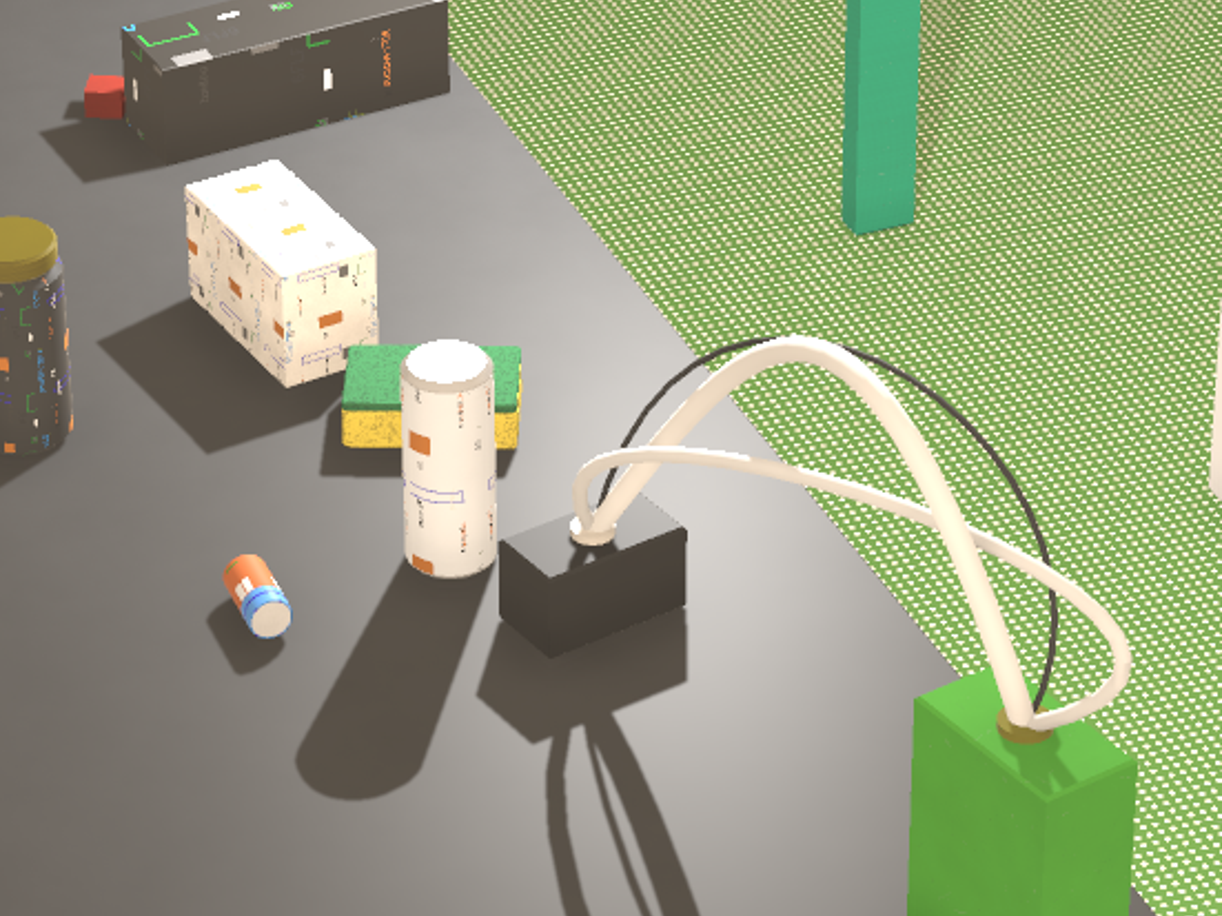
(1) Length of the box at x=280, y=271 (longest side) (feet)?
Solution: 0.5
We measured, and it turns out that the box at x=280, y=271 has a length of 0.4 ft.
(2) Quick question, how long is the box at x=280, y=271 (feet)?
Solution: 0.4
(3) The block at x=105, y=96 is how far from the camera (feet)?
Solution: 9.8
